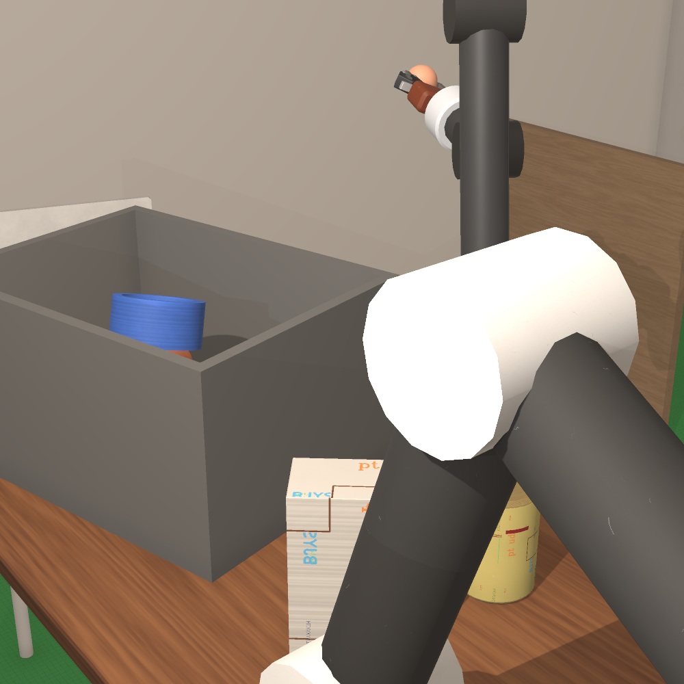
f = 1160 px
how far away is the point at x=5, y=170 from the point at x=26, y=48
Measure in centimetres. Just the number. 38.8
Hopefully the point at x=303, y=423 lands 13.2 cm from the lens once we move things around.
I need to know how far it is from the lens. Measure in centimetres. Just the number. 115.2
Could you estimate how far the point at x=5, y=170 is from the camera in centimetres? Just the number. 367.2
